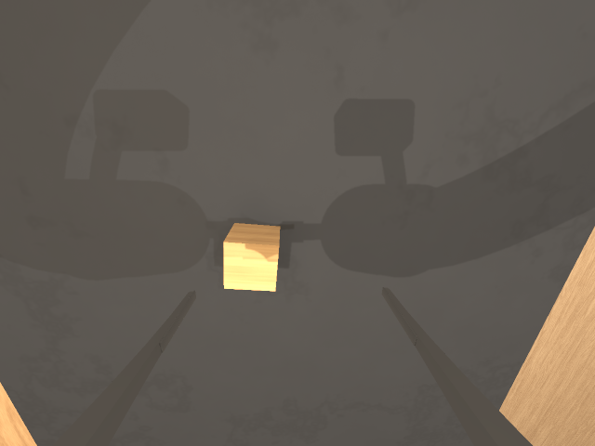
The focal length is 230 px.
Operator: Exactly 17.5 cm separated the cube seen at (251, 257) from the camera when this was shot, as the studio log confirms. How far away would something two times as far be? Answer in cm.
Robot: 35 cm
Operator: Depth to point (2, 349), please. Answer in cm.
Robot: 24.3 cm
